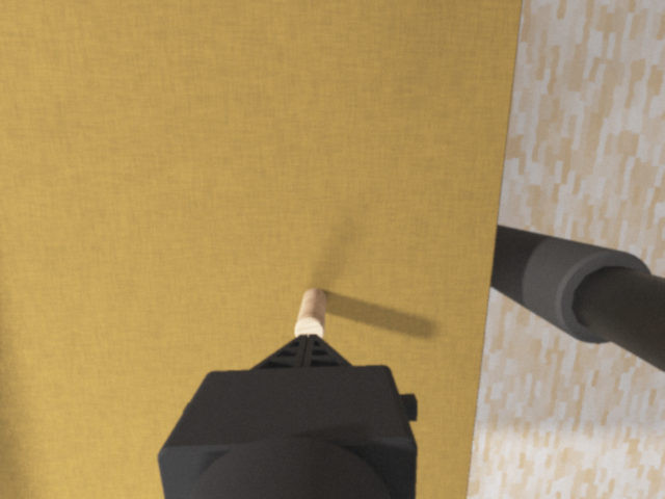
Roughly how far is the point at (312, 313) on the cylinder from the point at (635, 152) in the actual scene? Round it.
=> Approximately 129 centimeters
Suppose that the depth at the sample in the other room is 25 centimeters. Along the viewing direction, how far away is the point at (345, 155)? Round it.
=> Approximately 28 centimeters
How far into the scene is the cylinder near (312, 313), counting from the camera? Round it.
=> Approximately 24 centimeters
